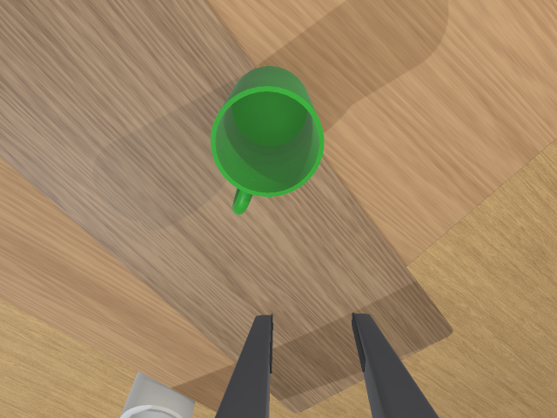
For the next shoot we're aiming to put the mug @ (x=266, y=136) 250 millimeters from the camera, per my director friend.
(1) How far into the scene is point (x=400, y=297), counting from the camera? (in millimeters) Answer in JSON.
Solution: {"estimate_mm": 432}
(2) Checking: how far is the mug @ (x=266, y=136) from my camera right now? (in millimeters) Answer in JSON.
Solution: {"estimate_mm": 347}
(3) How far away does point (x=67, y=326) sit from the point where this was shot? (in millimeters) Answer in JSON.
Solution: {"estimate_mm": 450}
